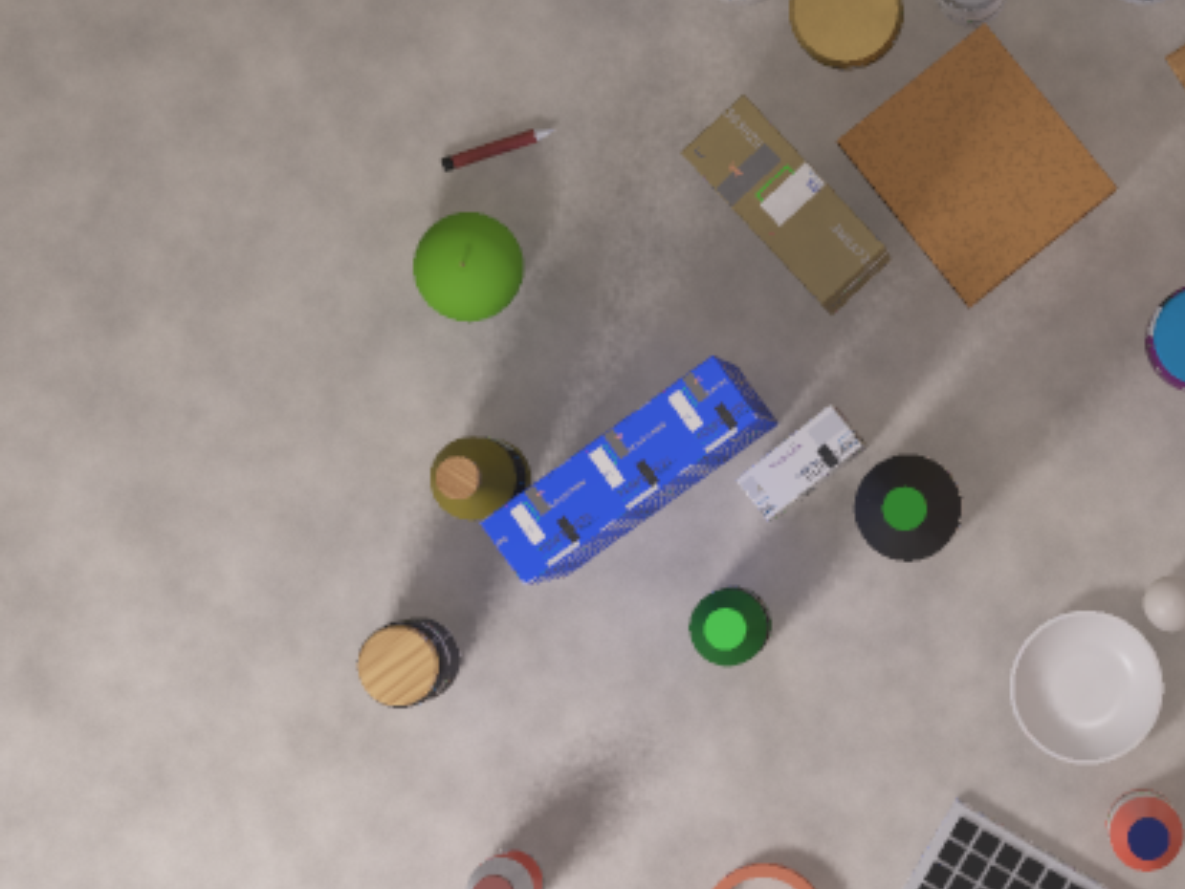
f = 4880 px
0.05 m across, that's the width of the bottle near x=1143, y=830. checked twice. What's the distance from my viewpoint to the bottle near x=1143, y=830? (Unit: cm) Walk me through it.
Physical size = 5.0 cm (given)
Edge pixels: (1108, 830), (1180, 830)
Apparent size = 1180 − 1108 = 72 px
Depth = focal length × physical size ÷ apparent size = 4880 × 5.0 ÷ 72 = 338.9 cm
